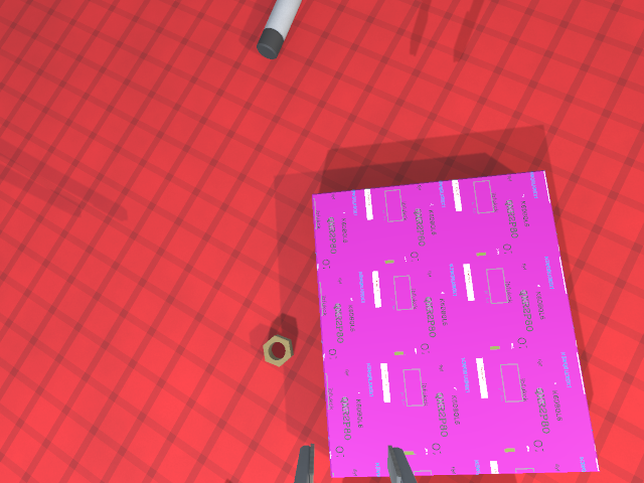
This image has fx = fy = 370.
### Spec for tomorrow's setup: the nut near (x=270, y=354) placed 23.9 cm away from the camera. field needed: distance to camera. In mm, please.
227

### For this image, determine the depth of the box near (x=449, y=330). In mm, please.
202

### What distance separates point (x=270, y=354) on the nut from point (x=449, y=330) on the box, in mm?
106

